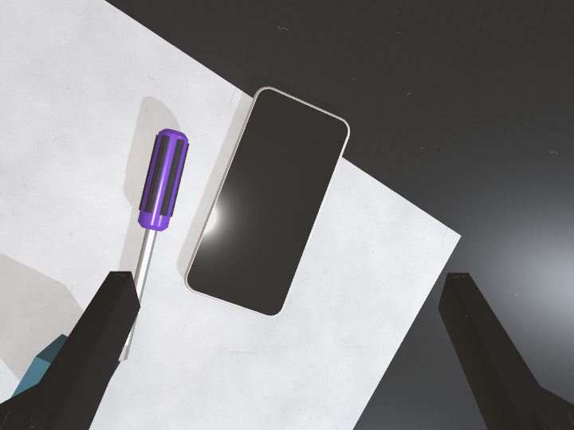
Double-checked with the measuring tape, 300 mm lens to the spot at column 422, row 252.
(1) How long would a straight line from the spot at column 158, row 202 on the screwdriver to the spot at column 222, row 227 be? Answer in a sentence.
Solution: I get 43 mm.
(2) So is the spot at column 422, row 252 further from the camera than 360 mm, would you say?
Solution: no
